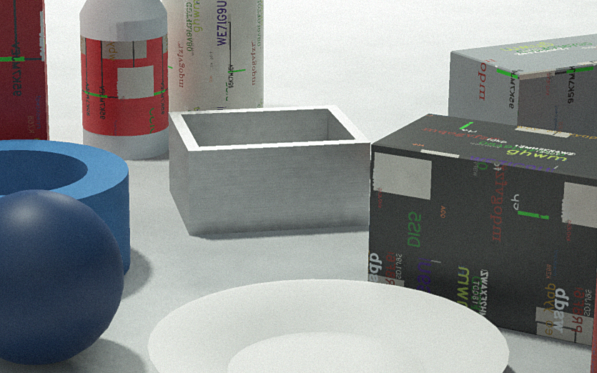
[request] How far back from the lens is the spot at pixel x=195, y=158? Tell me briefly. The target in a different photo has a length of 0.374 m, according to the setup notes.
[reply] Depth: 0.804 m.
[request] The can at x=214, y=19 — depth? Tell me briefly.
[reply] Maybe 0.981 m.
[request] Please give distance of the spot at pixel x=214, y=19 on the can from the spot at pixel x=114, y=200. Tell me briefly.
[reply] Around 0.27 m.
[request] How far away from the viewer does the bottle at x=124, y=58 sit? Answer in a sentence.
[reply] I'd estimate 0.928 m.
